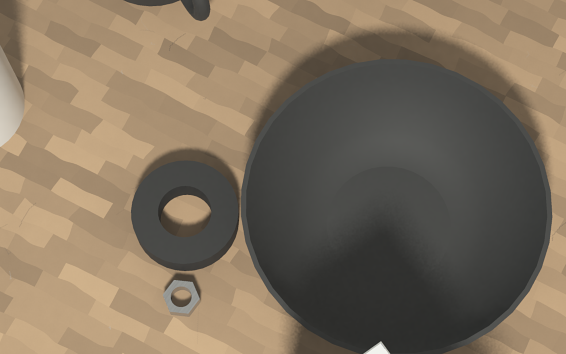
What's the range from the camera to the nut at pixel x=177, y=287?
It's roughly 749 millimeters from the lens.
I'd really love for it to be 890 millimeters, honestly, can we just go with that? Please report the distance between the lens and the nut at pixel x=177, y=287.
Looks like 749 millimeters.
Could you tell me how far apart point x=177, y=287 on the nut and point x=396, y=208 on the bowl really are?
I get 142 millimeters.
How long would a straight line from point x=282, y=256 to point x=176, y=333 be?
Roughly 79 millimeters in a straight line.
